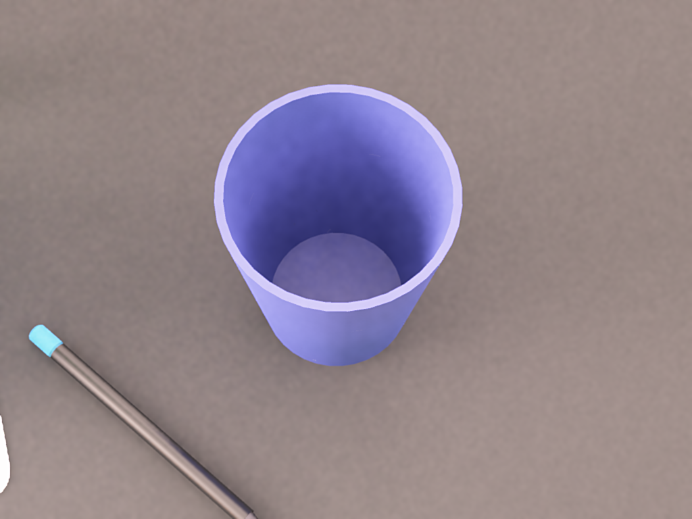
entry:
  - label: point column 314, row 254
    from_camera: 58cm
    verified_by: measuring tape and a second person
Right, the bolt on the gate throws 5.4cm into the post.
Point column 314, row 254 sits 58cm from the camera.
